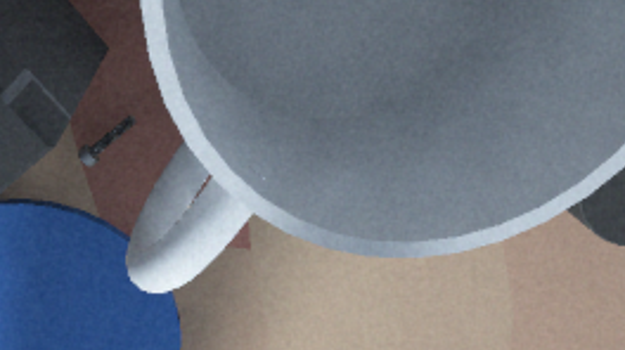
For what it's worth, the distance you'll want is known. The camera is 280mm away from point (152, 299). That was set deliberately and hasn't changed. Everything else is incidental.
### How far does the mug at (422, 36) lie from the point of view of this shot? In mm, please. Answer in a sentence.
The camera is separated from the mug at (422, 36) by 262mm.

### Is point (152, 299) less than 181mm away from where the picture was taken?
no

